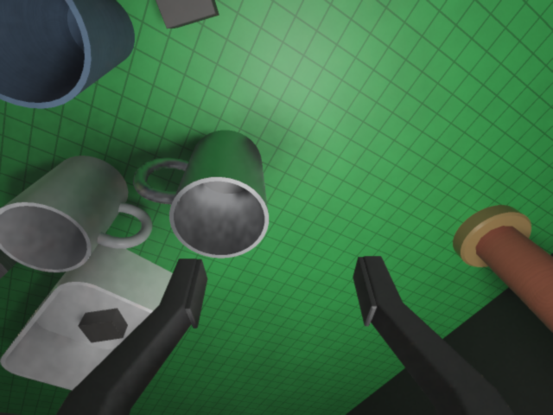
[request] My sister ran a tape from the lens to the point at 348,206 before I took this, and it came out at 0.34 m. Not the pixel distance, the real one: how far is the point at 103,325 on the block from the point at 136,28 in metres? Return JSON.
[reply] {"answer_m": 0.347}
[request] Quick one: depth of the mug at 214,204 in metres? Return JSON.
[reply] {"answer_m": 0.288}
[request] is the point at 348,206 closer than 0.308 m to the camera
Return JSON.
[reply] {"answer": false}
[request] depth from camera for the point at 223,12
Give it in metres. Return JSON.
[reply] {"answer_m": 0.23}
